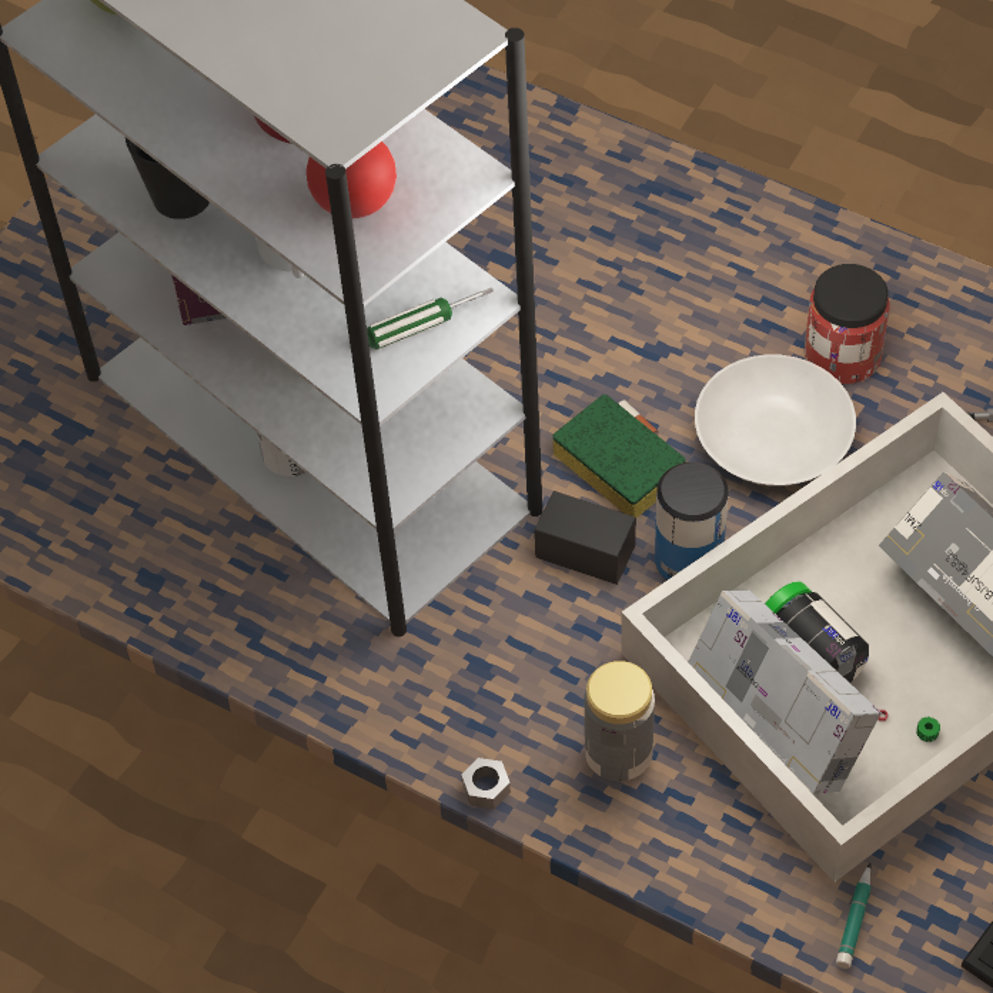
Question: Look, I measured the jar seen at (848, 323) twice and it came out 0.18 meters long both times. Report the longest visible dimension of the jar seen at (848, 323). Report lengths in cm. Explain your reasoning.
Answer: Real span = 18.0 cm (from the question)
Answer: 18.0 cm
